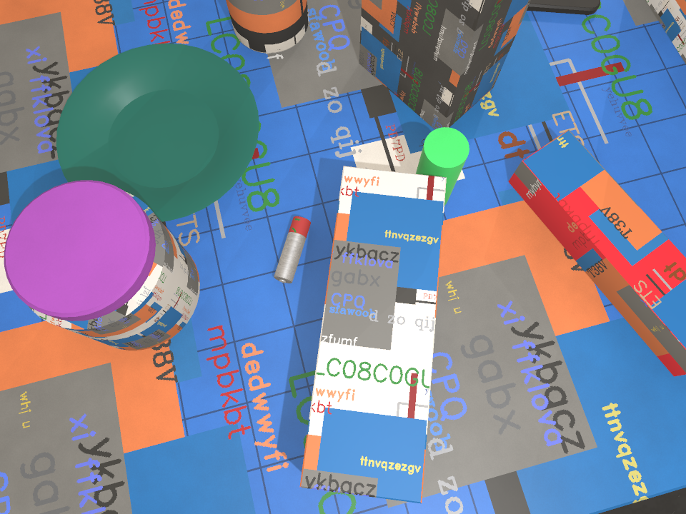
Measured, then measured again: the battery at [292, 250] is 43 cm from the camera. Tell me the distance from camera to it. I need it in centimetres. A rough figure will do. 43 cm
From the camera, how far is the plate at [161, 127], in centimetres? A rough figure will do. 47 cm
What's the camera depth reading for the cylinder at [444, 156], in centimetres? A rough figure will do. 38 cm
